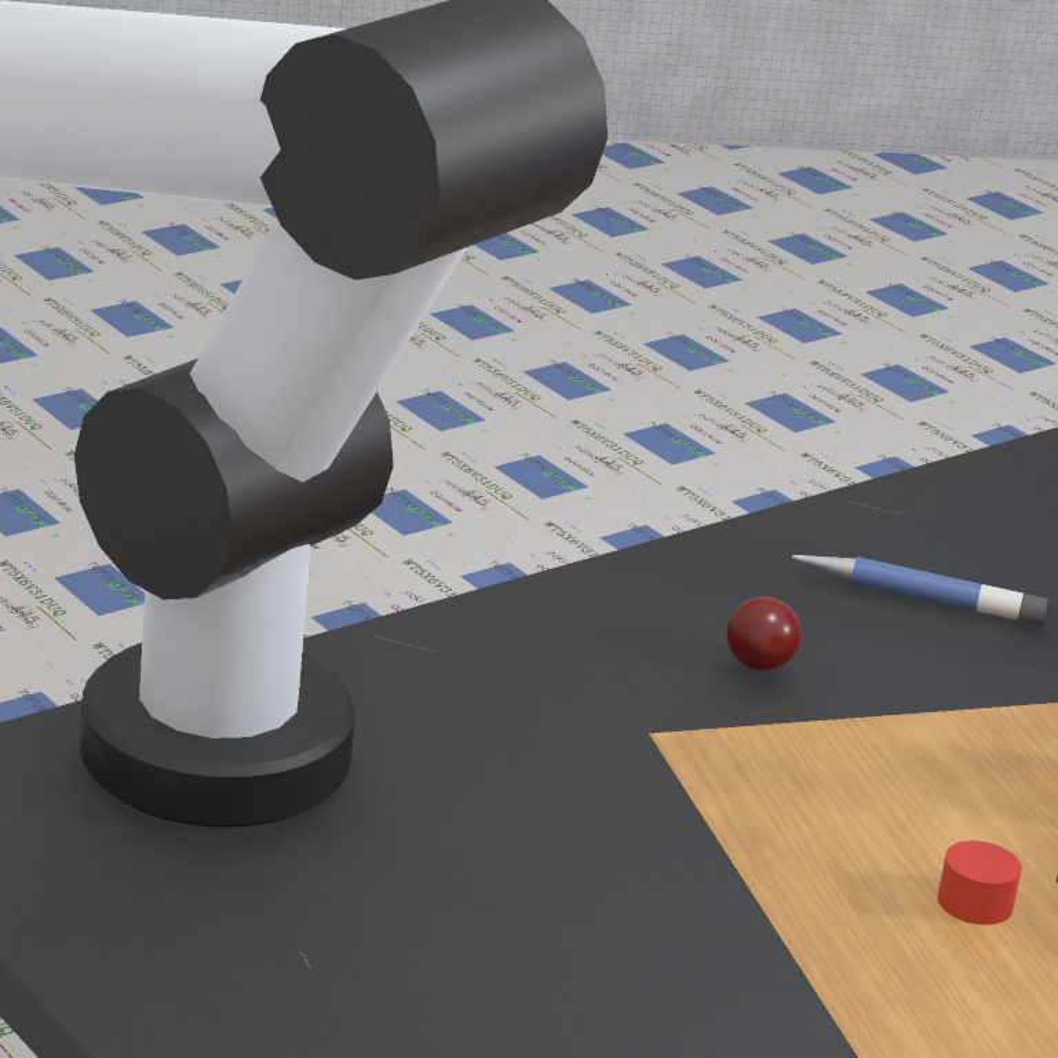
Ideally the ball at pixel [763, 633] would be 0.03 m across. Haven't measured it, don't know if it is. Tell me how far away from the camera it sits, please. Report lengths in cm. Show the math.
True span ≈ 3.8 cm
Edges: (738, 607), (789, 659)
Apparent span = √((789 − 738)² + (659 − 607)²) = 73 px
Focal length ≈ 3000 px
Depth = focal length × true span ÷ apparent span = 3000 × 3.8 ÷ 73 = 156.2 cm
